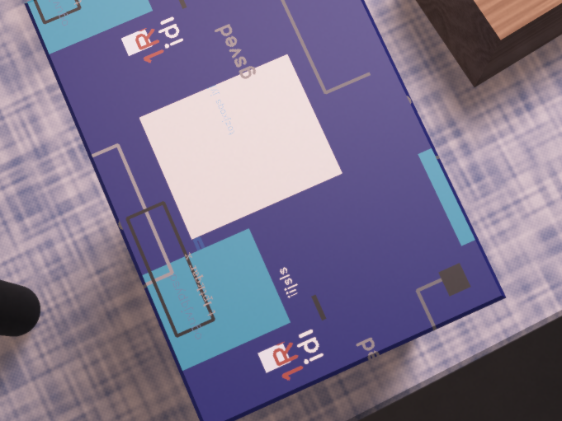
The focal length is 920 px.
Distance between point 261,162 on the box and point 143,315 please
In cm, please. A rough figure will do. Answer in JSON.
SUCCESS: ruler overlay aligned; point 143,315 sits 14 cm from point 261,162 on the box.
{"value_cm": 14}

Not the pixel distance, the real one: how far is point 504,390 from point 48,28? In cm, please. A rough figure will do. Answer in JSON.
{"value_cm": 77}

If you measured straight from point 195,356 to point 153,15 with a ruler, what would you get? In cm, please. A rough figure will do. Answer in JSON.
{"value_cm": 6}

